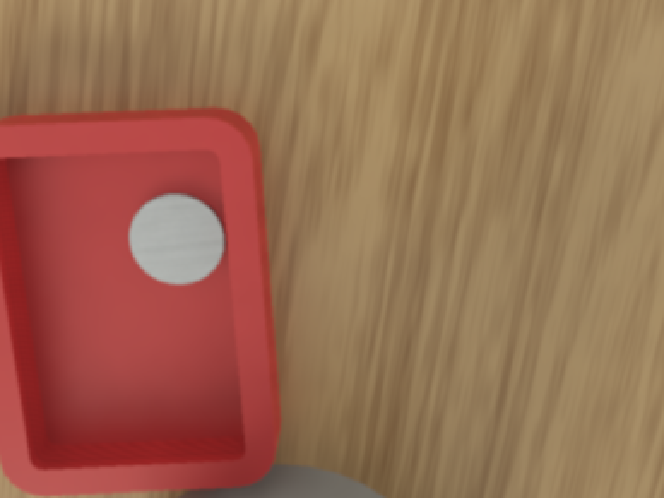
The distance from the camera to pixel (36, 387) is 9.8 inches.
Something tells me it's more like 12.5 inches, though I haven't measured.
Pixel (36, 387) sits 9.8 inches from the camera.
